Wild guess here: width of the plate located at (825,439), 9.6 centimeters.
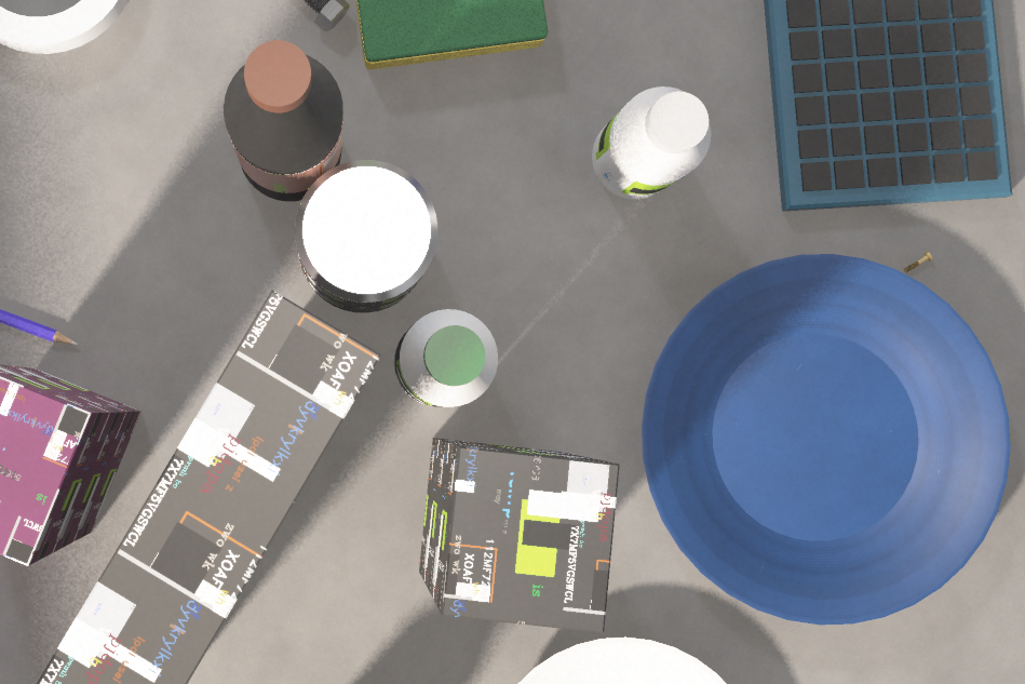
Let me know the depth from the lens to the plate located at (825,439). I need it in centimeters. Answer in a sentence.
Measured from the camera, the plate located at (825,439) is 97 cm away.

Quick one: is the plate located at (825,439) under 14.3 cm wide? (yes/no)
No.

